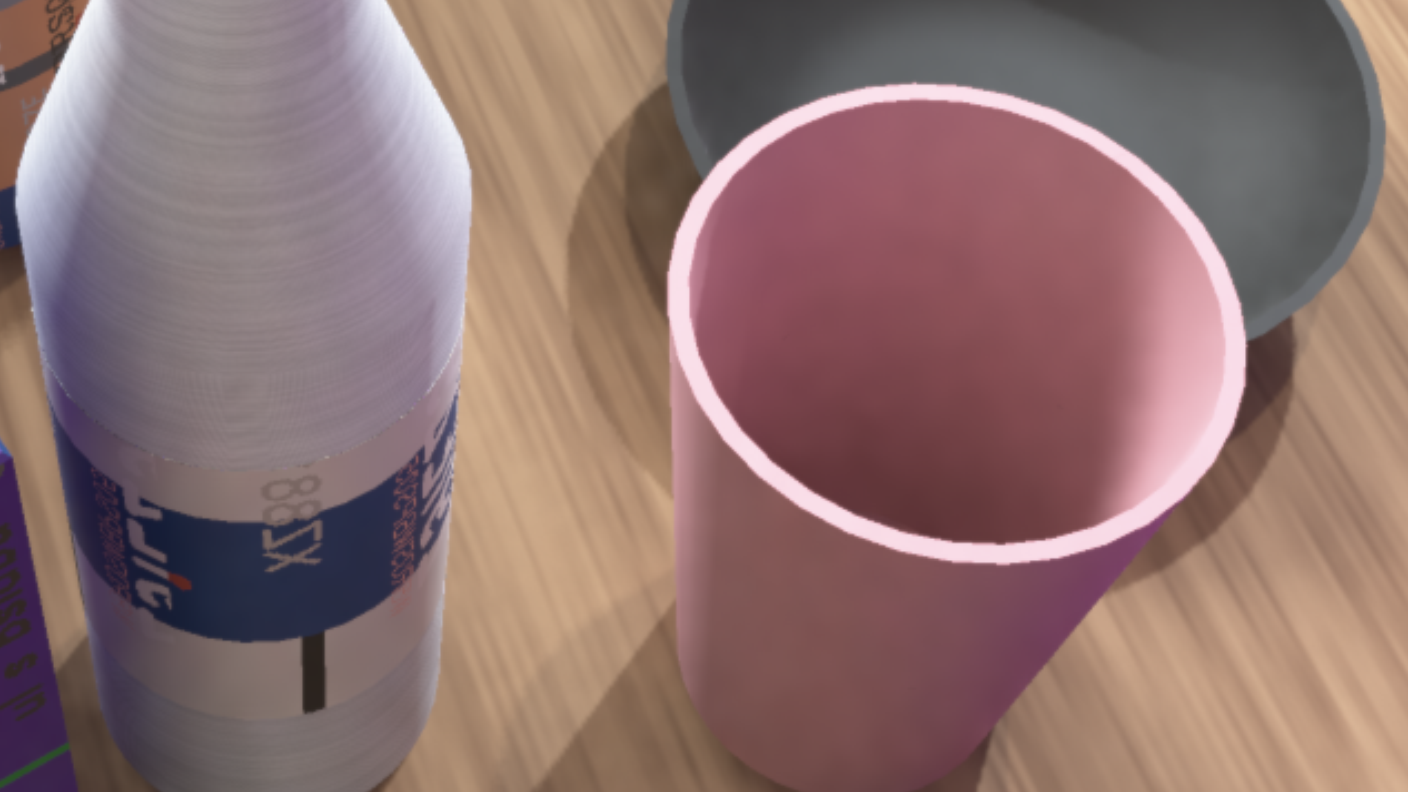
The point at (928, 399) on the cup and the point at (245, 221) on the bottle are 0.175 meters apart.
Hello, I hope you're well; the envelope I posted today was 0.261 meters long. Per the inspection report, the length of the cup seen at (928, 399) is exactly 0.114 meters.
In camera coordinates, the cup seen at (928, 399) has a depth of 0.457 meters.
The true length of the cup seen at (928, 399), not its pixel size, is 0.114 meters.
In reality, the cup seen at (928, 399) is 0.08 meters wide.
